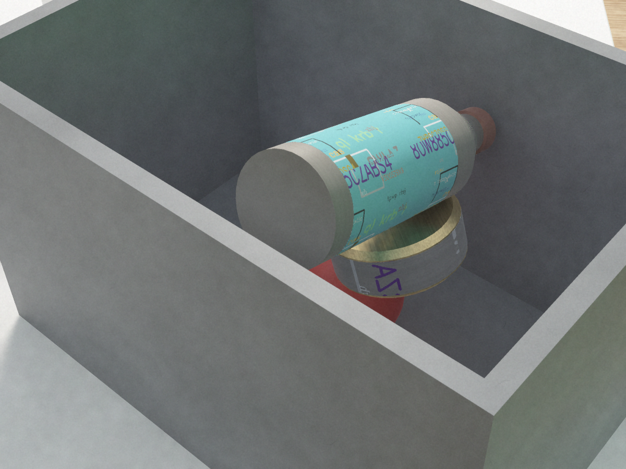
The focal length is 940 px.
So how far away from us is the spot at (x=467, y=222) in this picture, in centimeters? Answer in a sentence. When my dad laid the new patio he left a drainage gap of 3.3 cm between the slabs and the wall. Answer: The spot at (x=467, y=222) has a depth from the camera of 68.2 cm.
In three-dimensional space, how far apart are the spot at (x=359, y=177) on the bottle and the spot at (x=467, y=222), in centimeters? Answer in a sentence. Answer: Between the spot at (x=359, y=177) on the bottle and the spot at (x=467, y=222), the distance is 24 cm.
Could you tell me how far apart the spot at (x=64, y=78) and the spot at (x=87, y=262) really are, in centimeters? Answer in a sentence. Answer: The direct distance between the spot at (x=64, y=78) and the spot at (x=87, y=262) works out to 13.4 cm.
